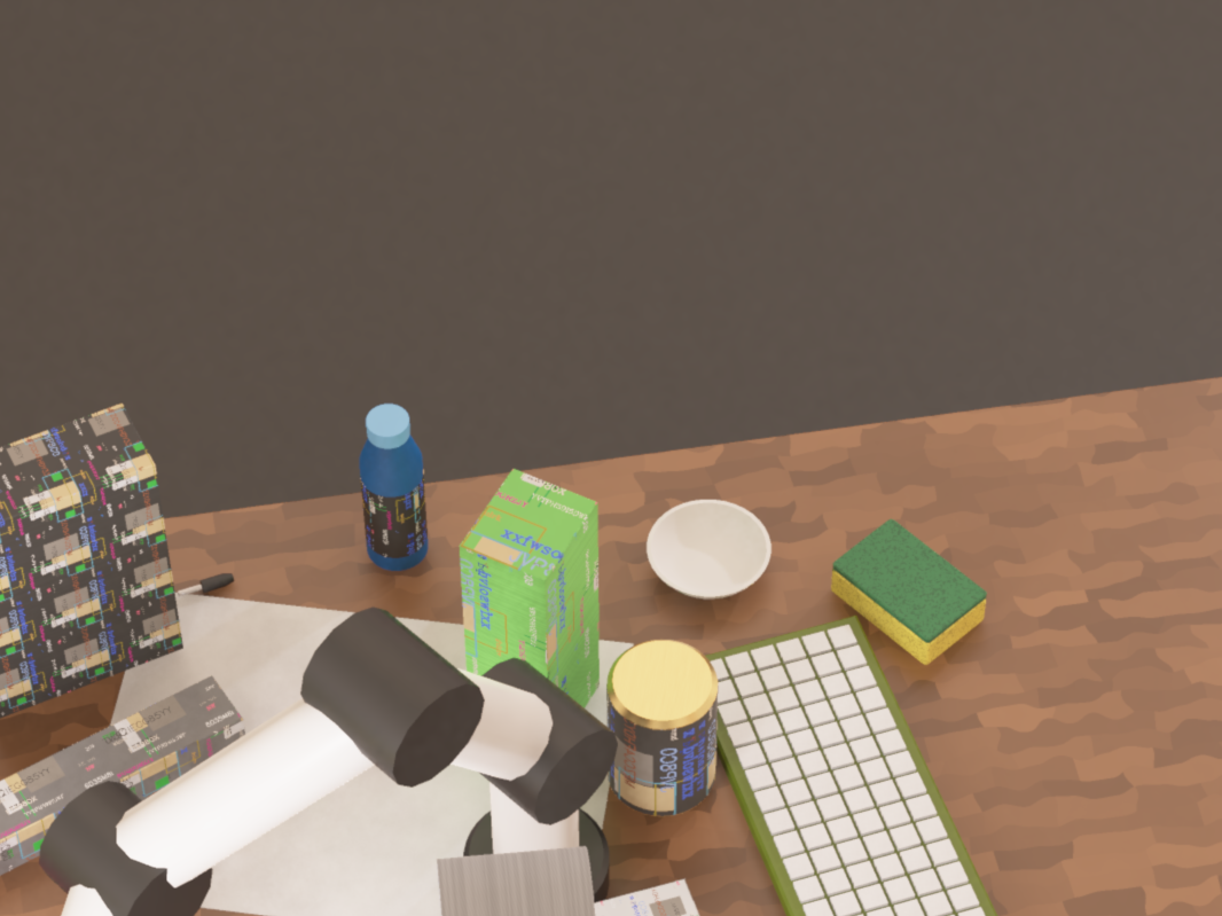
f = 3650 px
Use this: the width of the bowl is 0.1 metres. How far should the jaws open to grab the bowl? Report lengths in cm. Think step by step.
True size = 10.0 cm (your figure)
So the width is 10.0 cm.
